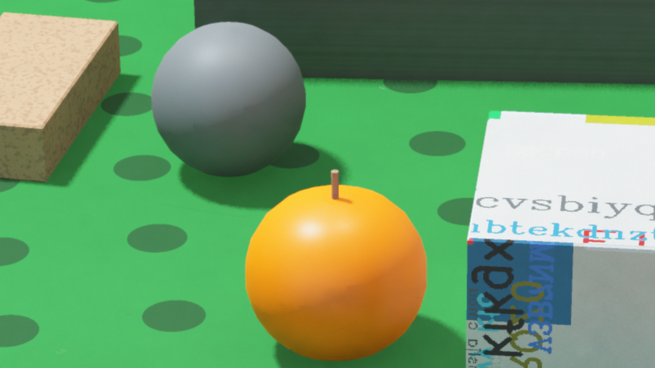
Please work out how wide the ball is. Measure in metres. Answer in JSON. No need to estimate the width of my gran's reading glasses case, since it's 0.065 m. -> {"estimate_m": 0.059}
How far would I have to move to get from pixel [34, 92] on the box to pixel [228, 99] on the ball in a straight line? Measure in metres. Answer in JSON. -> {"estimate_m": 0.094}
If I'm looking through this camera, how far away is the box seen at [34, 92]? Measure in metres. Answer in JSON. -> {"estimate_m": 1.084}
